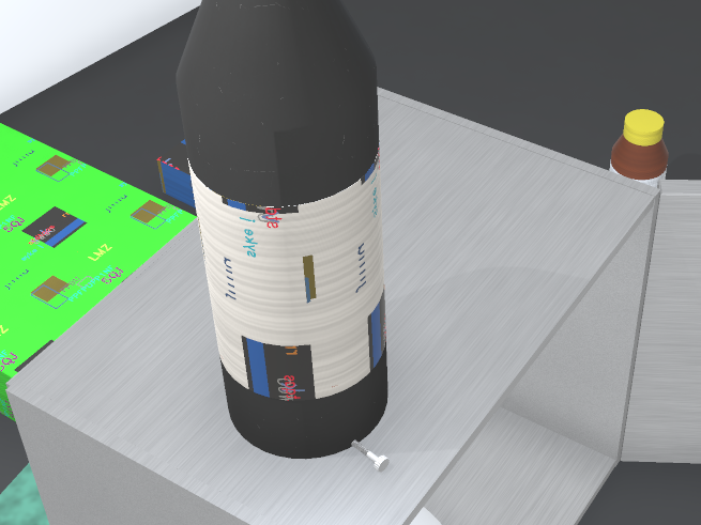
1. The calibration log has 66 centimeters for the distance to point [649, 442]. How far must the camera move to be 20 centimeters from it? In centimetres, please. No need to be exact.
46 centimeters.
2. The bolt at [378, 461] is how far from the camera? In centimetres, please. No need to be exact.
45 centimeters.
